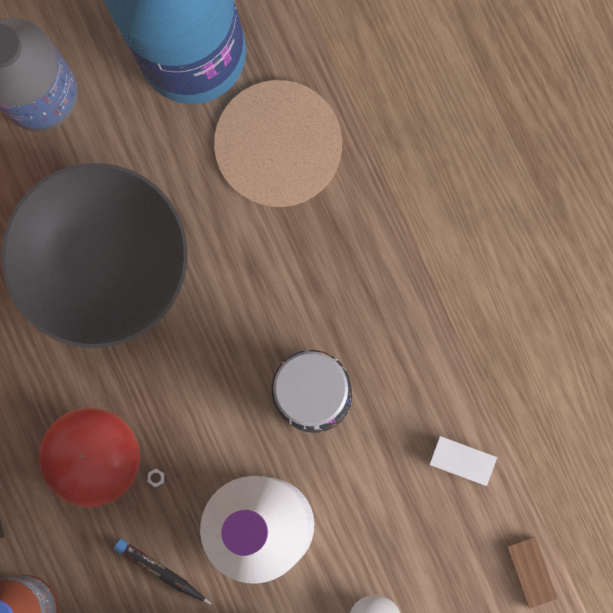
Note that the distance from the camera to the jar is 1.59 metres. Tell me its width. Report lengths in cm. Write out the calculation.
Distance from the camera = 159.0 cm (your figure)
Edge pixels: (283, 361), (341, 420)
Size in the image = sqrt((341 - 283)**2 + (420 - 361)**2) = 83 px
Focal length ~ 2110 px
Physical size = distance from the camera * size in the image / focal length = 159.0 * 83 / 2110 = 6.3 cm
